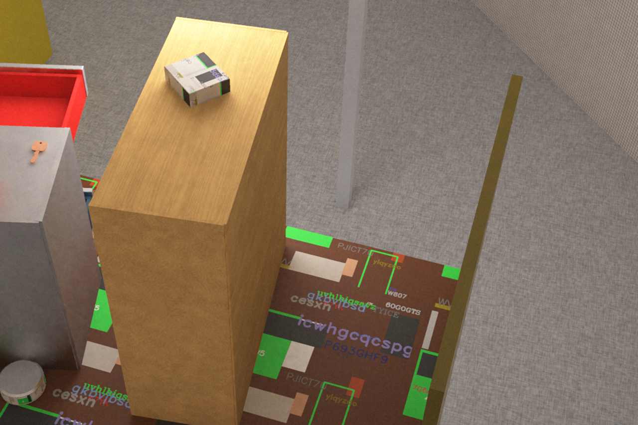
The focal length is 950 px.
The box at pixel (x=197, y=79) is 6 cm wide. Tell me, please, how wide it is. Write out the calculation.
Real span = 6.0 cm (your figure)
So the width is 6.0 cm.
